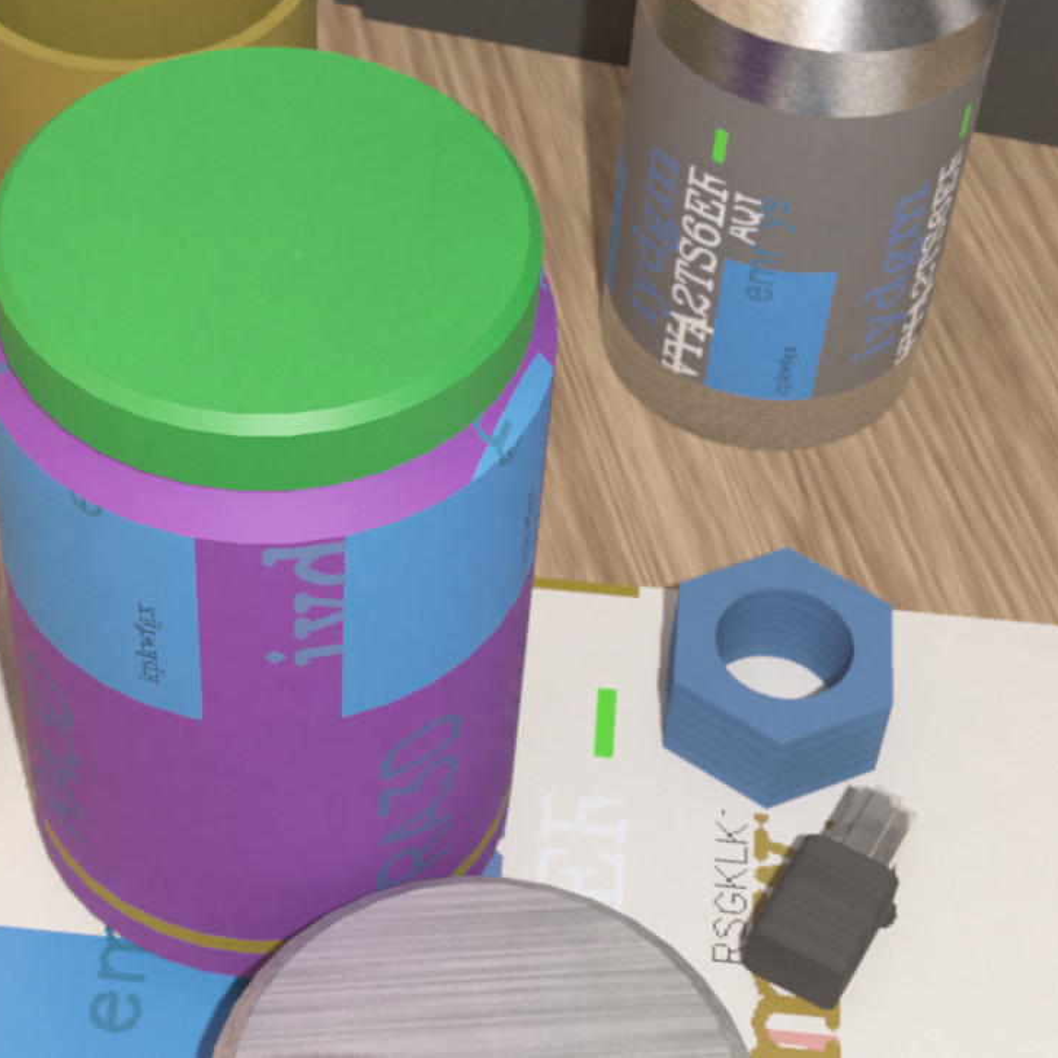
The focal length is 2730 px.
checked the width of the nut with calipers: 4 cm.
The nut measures 4 cm across.
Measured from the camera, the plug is 46.4 cm away.
